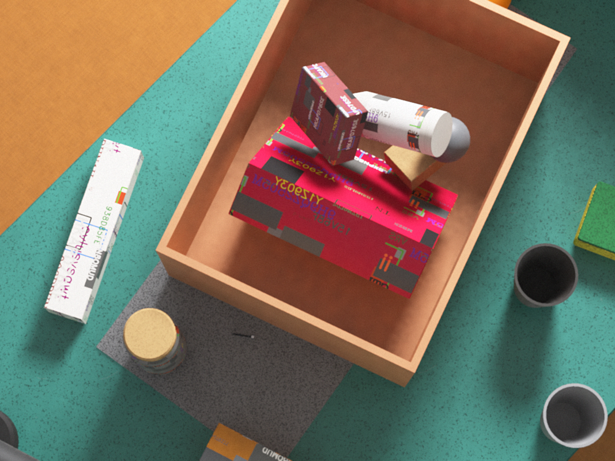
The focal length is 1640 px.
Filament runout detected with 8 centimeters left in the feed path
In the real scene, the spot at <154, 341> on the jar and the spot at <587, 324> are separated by 51 centimeters, point to point.
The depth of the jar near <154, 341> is 174 centimeters.
